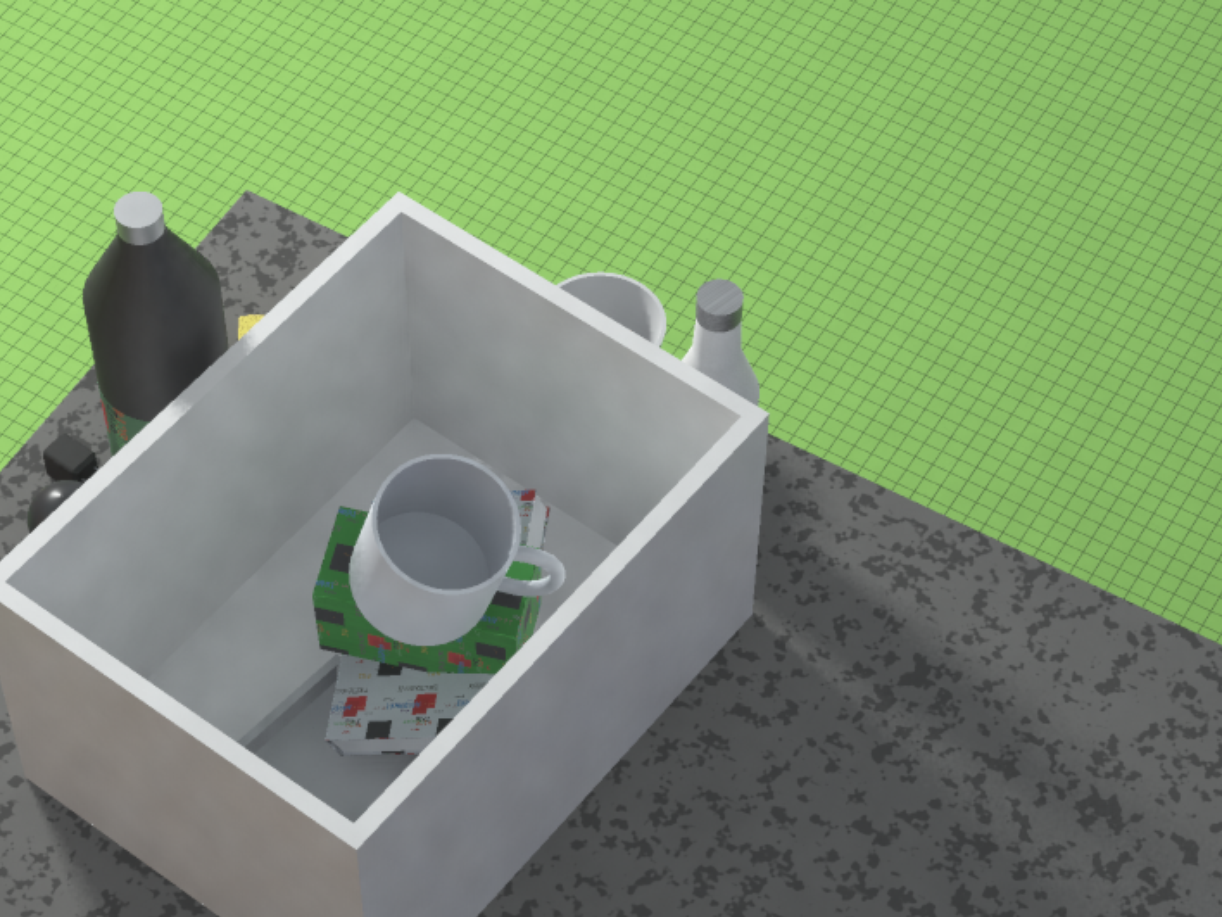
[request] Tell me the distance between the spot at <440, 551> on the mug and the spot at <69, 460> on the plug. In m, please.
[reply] 0.34 meters.
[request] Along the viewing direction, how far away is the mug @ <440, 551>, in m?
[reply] 2.04 meters.
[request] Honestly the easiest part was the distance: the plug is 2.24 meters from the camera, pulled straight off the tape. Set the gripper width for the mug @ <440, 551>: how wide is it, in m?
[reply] 0.12 meters.
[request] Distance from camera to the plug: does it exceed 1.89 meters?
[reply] Yes.
